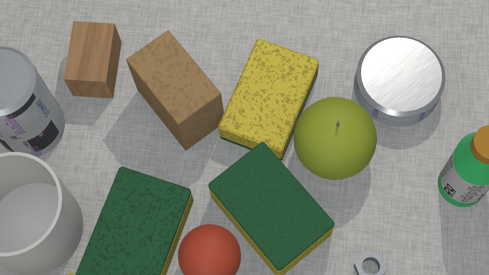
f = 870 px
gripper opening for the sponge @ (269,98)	6.8 centimeters.
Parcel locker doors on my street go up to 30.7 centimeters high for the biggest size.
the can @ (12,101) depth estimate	74.3 centimeters.
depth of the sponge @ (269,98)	83.1 centimeters.
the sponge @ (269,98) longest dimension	10.5 centimeters.
